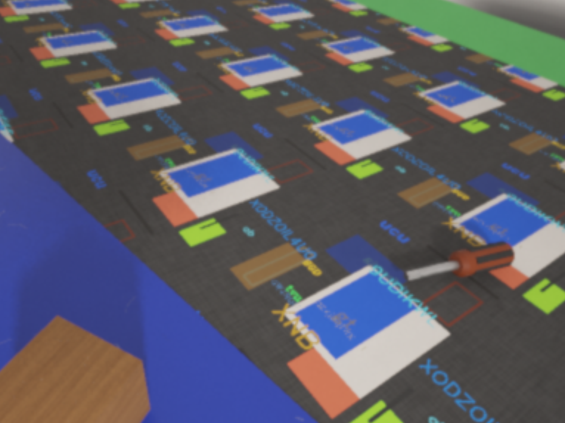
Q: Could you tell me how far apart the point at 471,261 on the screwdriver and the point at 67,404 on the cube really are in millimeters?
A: Straight line: 287mm.
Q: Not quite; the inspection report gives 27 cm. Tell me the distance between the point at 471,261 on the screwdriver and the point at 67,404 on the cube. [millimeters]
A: I get 270mm.
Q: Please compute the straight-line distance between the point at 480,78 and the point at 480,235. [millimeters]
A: It comes to 348mm.
